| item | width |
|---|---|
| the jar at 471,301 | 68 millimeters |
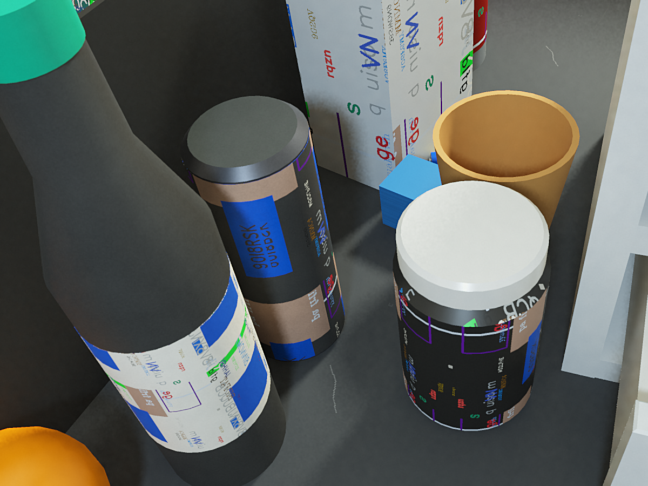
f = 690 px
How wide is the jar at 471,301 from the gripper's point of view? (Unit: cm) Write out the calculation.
True span = 6.8 cm, as given
So the width is 6.8 cm.
